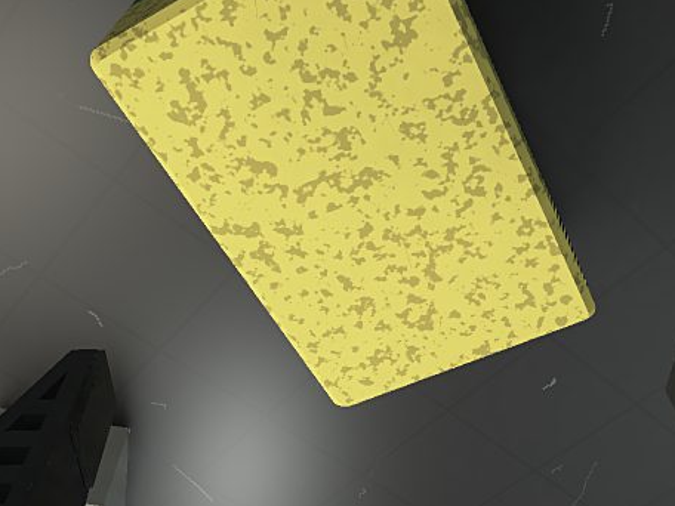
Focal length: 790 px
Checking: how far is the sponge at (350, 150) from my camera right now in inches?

6.3 inches.

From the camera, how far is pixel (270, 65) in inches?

5.9 inches.

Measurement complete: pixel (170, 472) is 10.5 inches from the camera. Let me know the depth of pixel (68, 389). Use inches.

4.2 inches.

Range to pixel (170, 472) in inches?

10.5 inches.

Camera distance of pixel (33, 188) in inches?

8.2 inches.

